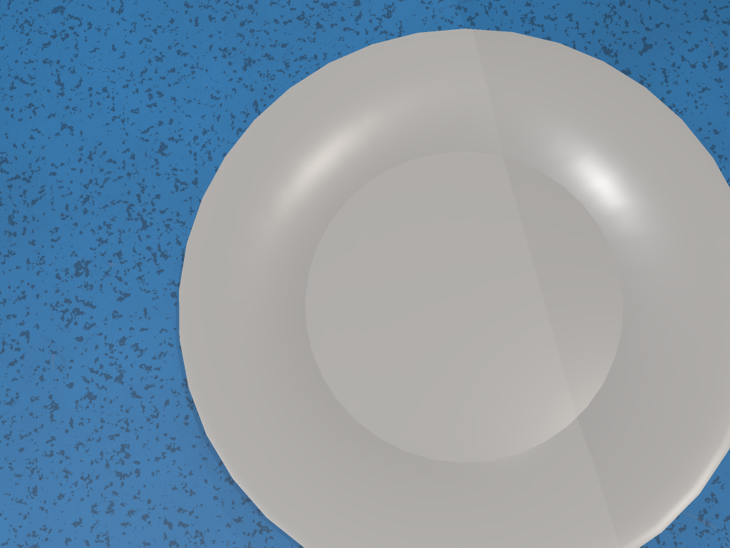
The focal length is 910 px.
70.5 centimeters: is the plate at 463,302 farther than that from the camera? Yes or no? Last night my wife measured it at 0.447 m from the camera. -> no
